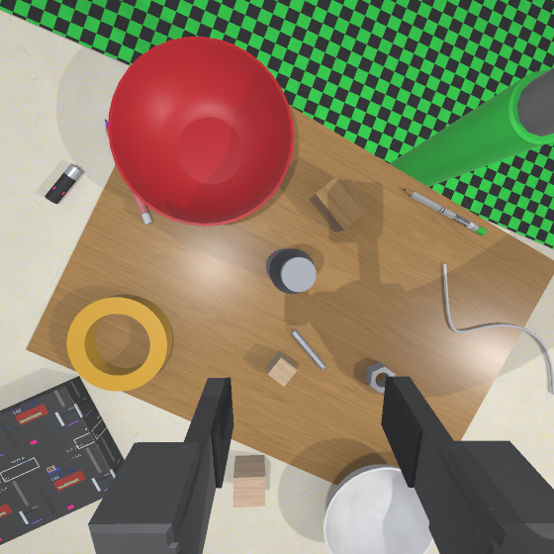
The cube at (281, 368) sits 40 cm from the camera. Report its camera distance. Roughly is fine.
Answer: 40 cm, as you mentioned.
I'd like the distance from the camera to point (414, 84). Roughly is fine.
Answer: It's 125 cm away.
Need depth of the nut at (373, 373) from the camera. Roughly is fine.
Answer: That's 42 cm.
